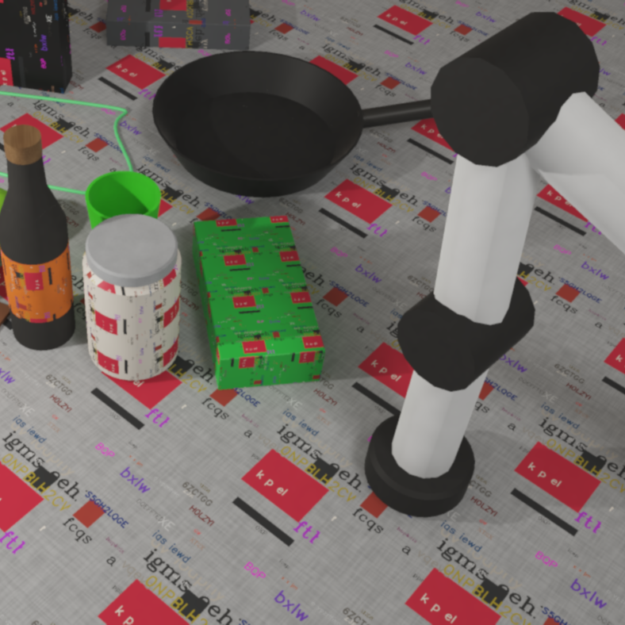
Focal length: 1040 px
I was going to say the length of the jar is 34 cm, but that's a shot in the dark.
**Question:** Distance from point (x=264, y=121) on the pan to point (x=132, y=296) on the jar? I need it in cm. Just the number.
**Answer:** 43.4

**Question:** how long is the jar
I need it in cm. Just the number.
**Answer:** 15.3

